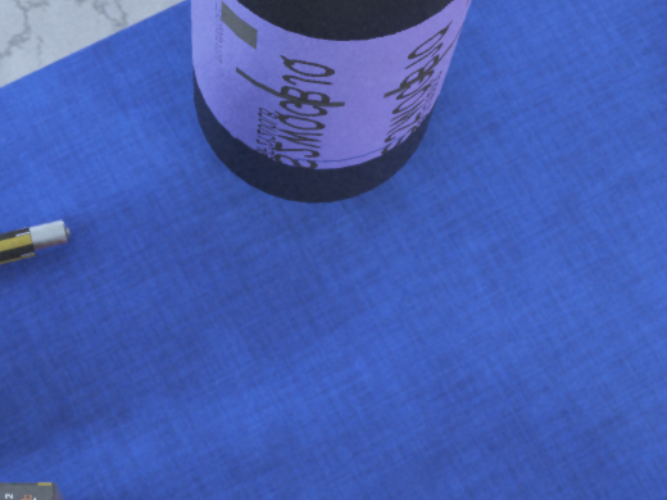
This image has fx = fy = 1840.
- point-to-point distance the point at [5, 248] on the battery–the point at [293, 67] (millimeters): 154
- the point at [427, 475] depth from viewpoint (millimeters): 637
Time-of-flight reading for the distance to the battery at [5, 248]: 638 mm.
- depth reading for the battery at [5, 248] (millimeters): 638
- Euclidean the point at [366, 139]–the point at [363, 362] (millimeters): 89
